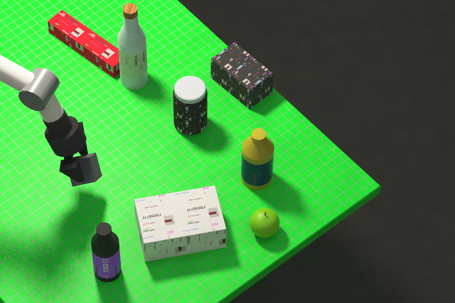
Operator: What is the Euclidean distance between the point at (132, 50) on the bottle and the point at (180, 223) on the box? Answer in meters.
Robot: 0.41 m
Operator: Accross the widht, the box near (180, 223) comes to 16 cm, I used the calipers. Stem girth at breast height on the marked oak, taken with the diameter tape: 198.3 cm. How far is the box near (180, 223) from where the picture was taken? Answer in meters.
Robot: 2.92 m
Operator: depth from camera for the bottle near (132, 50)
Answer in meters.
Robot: 3.09 m
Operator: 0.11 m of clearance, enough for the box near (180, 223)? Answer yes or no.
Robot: no
